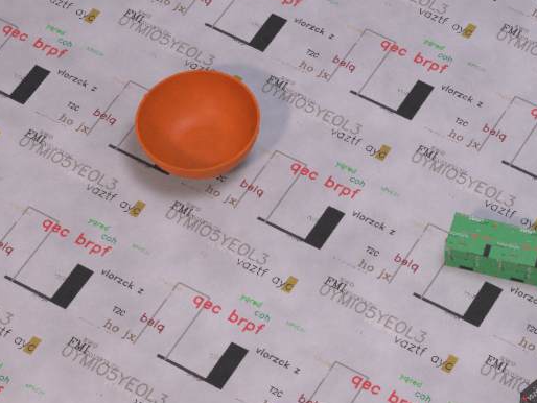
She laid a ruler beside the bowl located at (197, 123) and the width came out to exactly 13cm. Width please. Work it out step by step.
True size = 13.0 cm (your figure)
So the width is 13.0 cm.
